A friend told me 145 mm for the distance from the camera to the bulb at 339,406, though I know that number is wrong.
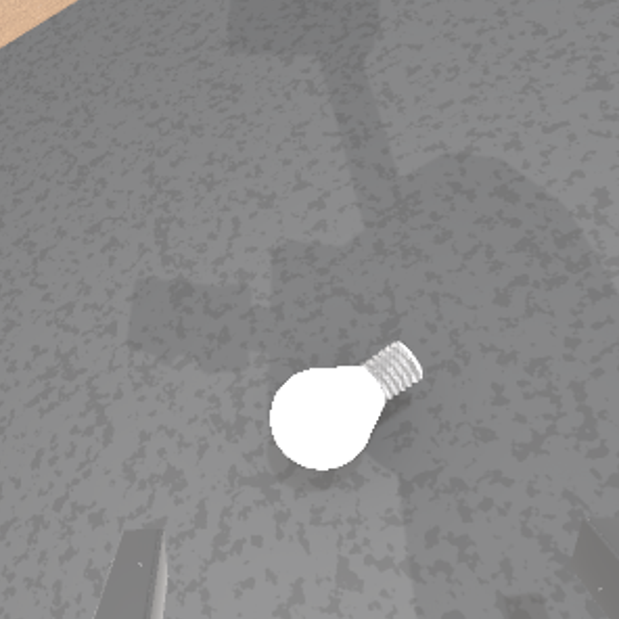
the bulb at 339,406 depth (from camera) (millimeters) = 164
